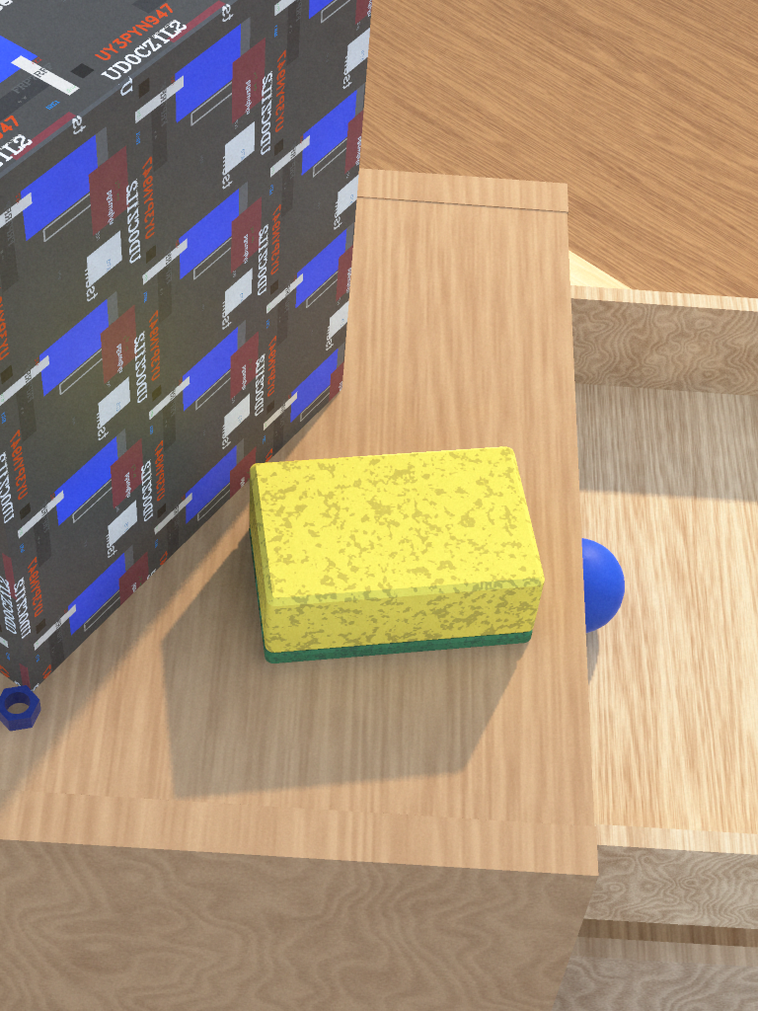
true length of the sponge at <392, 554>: 10 centimeters
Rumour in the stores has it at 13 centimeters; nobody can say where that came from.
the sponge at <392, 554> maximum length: 10 centimeters
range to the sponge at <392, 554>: 62 centimeters
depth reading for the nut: 62 centimeters
